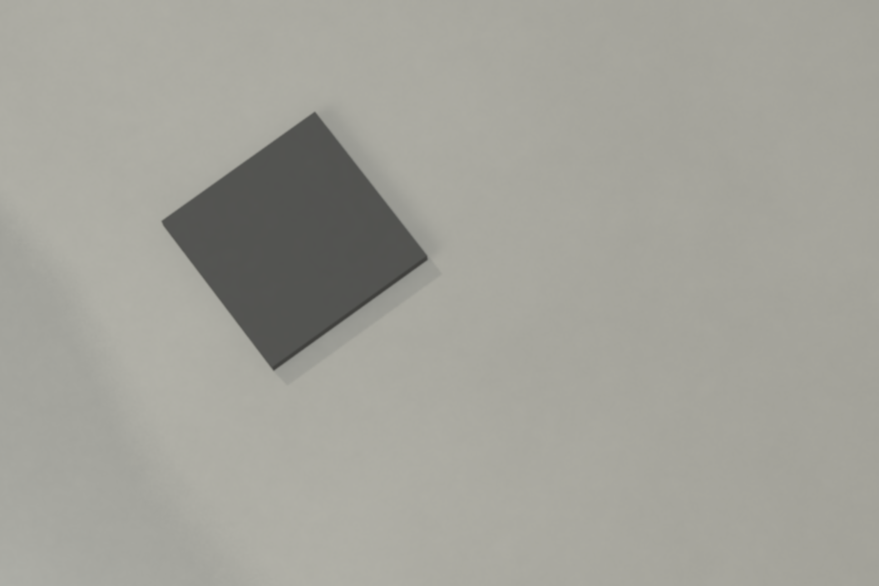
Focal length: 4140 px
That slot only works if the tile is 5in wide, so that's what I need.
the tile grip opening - 2in.
